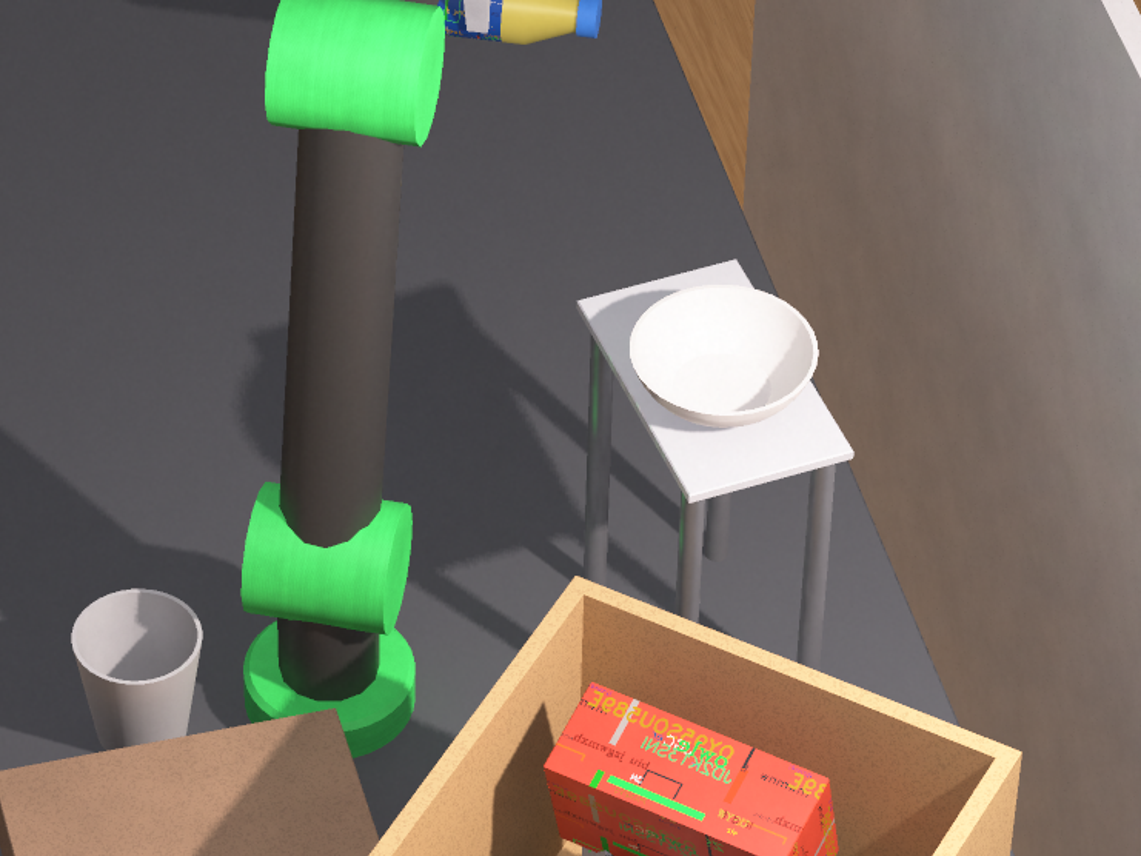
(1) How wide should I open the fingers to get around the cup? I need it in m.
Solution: 0.08 meters
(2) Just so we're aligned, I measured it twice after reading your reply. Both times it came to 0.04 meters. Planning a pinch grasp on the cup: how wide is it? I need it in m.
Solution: 0.04 meters
